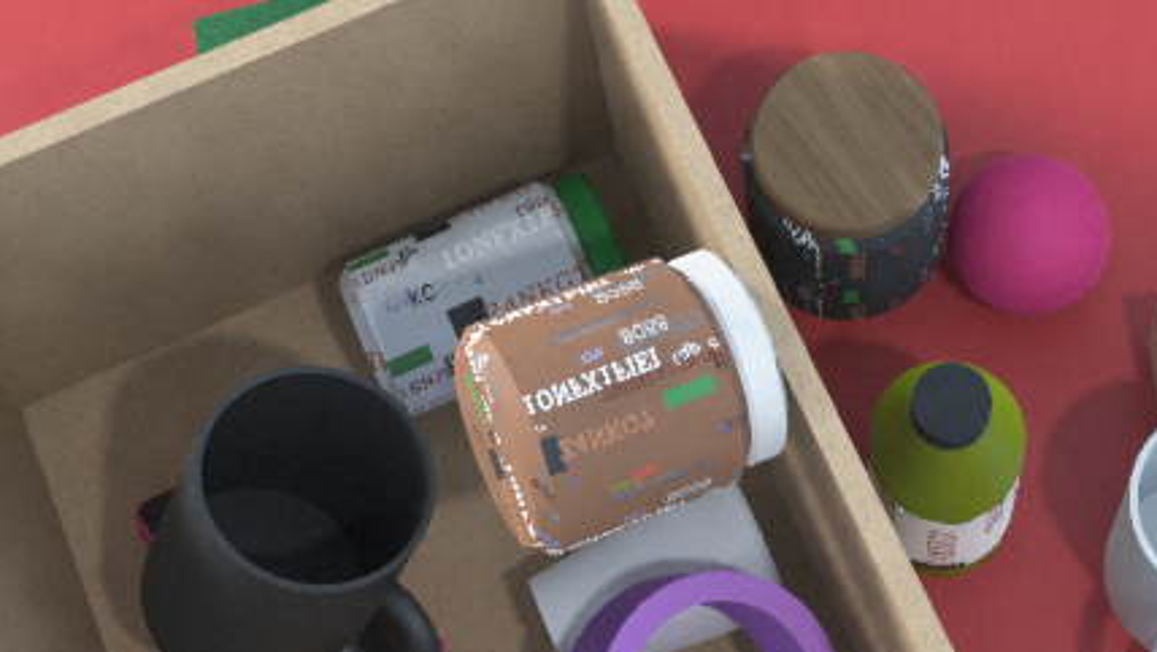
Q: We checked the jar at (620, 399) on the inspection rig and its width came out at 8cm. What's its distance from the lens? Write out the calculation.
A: Physical size ~ 8.0 cm, as given
Endpoints: (477, 454), (769, 338)
Size in pixels = sqrt((769 - 477)**2 + (454 - 338)**2) = 314 px
Focal length ~ 2580 px
Distance = focal length * physical size / size in pixels = 2580 * 8.0 / 314 = 65.7 cm
